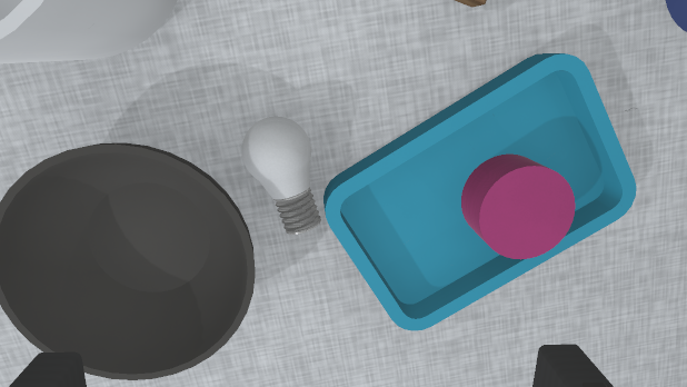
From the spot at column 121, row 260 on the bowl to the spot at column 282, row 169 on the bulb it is 0.092 metres.
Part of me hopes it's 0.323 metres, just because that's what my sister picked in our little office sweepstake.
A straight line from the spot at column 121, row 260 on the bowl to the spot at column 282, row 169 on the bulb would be 0.092 metres long.
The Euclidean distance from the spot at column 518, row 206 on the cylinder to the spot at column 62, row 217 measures 0.194 metres.
